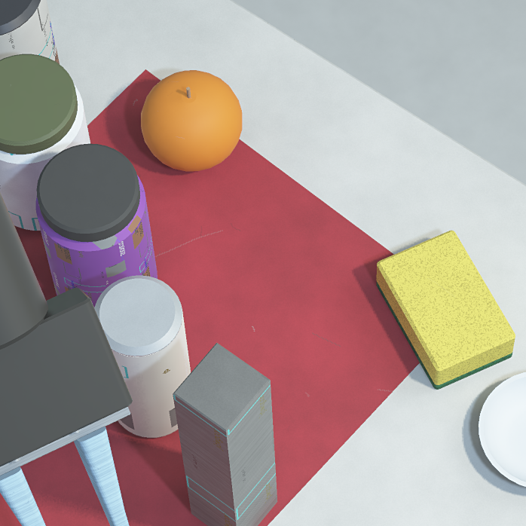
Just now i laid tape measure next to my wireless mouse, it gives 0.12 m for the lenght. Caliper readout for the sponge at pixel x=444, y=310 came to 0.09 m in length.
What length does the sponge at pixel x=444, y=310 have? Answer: 0.09 m
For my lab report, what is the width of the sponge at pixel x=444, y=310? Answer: 0.06 m
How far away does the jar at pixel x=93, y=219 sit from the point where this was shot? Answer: 1.35 m
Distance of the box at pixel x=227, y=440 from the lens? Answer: 1.23 m
